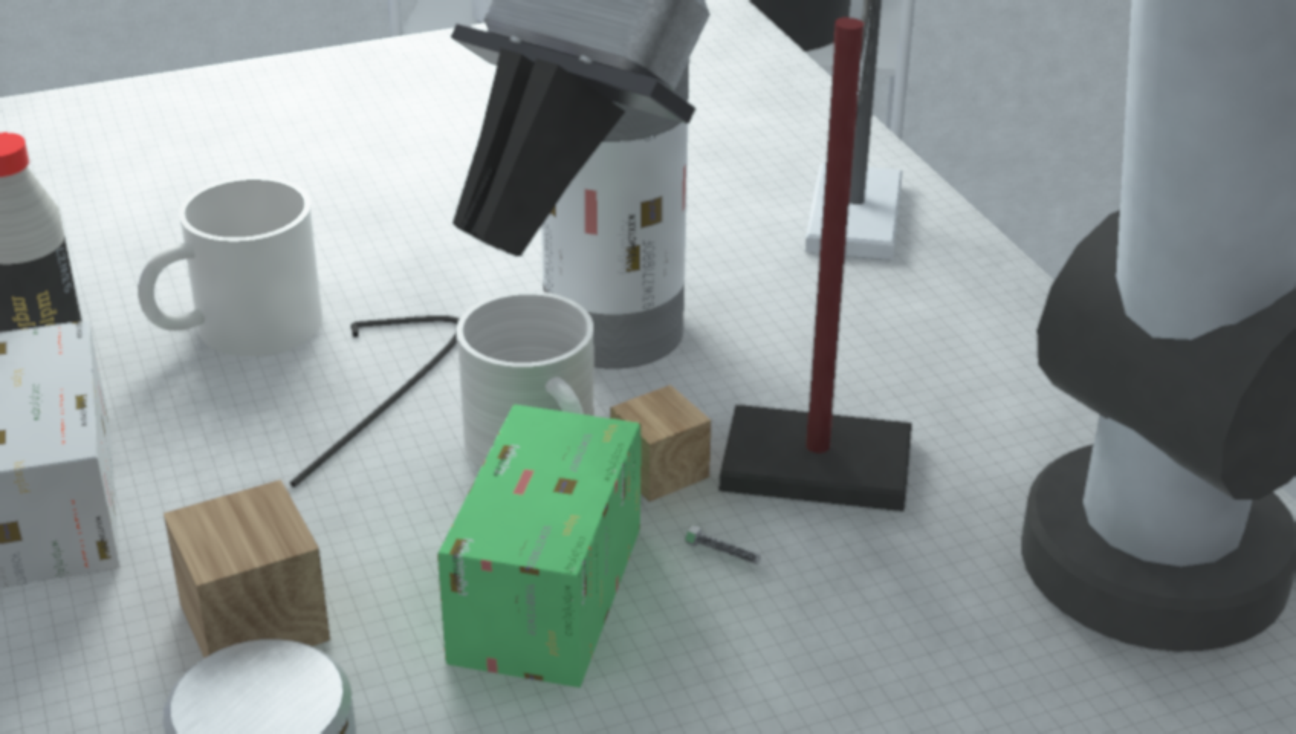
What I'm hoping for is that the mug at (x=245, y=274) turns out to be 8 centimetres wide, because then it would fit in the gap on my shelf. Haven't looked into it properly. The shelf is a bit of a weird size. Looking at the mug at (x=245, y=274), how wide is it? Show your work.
Depth ≈ 109.8 cm
Edges: (145, 266), (317, 266)
Size in the image = 317 − 145 = 172 px
Focal length ≈ 1820 px
Physical size = depth × size in the image / focal length = 109.8 × 172 / 1820 = 10.4 cm
